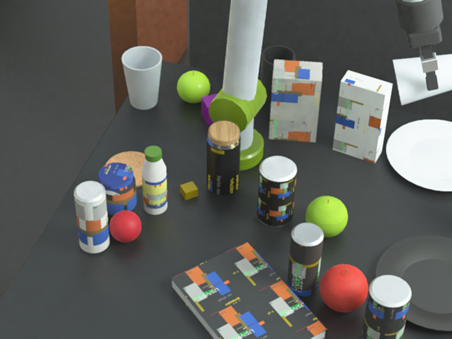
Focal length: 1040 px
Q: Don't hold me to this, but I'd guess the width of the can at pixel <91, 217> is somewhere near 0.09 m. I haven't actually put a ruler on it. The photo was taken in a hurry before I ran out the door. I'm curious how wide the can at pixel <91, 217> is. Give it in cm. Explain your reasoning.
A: Distance ≈ 178.7 cm
Endpoints: (77, 218), (107, 216)
Size in the image = √((107 − 77)² + (218 − 216)²) = 30 px
Physical size = distance × size in the image / focal length = 178.7 × 30 / 1040 = 5.2 cm
